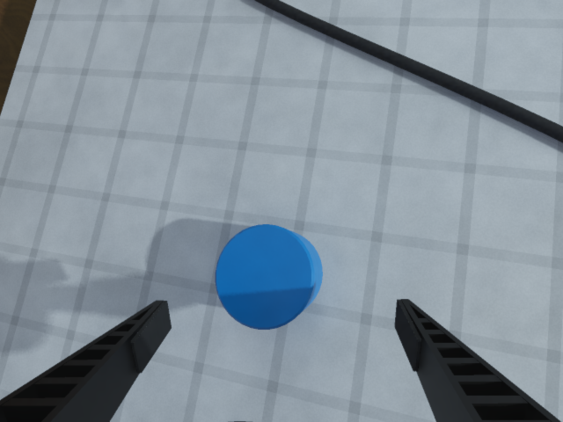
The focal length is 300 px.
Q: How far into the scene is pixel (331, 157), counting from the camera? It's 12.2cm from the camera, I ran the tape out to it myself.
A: 12.2cm
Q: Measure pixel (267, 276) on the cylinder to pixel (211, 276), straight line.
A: roughly 4cm
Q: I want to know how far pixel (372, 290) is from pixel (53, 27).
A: roughly 21.5cm
